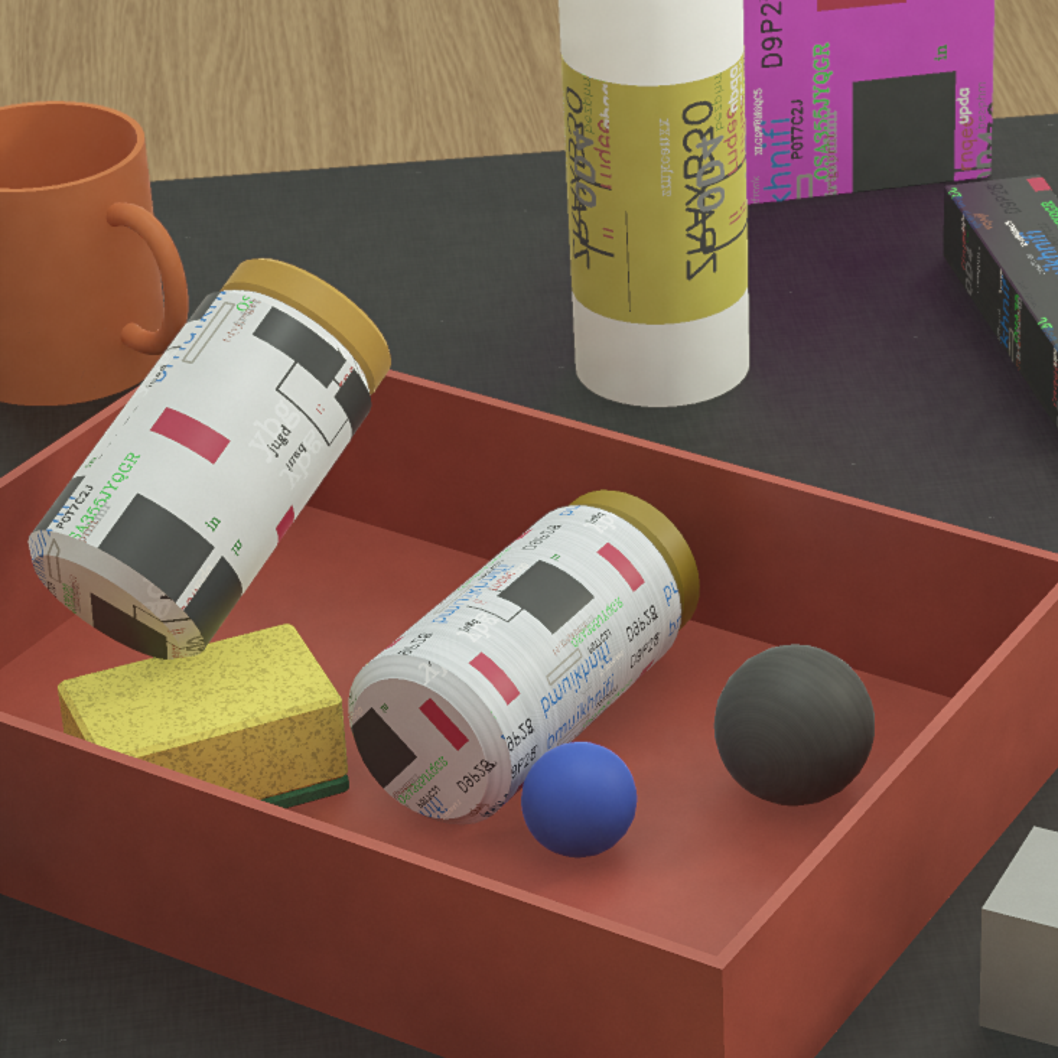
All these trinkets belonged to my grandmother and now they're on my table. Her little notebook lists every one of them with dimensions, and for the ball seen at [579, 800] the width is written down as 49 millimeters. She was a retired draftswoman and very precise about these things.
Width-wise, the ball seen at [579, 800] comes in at 49 millimeters.
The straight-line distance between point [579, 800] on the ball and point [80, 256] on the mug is 523 millimeters.
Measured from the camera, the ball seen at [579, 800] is 1464 millimeters away.
